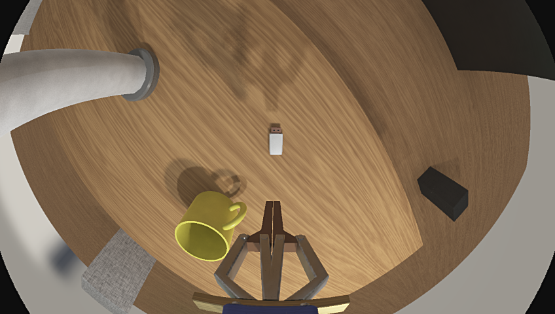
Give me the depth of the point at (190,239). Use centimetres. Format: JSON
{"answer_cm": 26.3}
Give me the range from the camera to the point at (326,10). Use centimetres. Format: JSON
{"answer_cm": 75.8}
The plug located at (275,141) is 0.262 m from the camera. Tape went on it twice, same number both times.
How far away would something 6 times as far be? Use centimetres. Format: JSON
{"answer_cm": 157.2}
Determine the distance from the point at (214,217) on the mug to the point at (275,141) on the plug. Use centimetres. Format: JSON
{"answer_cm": 14.2}
